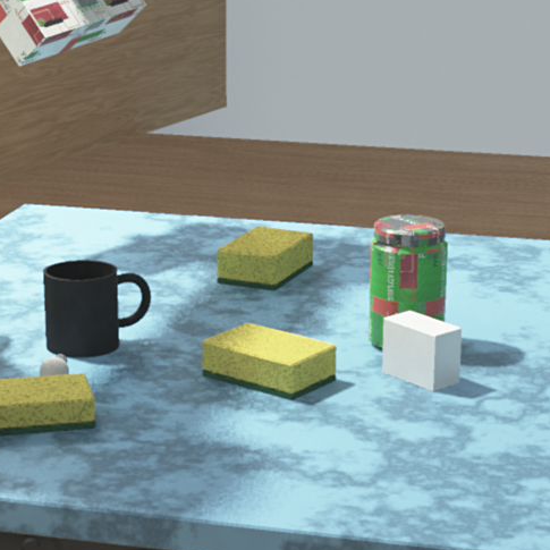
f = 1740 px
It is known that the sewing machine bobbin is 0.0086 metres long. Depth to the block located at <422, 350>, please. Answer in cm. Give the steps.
True span ≈ 7.5 cm
Edges: (384, 349), (459, 352)
Apparent span = √((459 − 384)² + (352 − 349)²) = 75 px
Depth = focal length × true span / apparent span = 1740 × 7.5 / 75 = 174.0 cm
